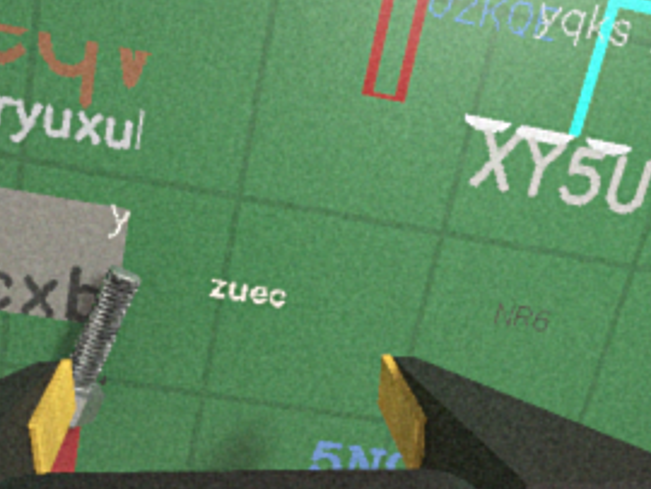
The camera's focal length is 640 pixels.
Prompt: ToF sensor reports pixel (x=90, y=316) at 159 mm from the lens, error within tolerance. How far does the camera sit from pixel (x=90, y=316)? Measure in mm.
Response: 159 mm.

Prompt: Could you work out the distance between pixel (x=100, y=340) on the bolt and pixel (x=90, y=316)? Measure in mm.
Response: 7 mm.

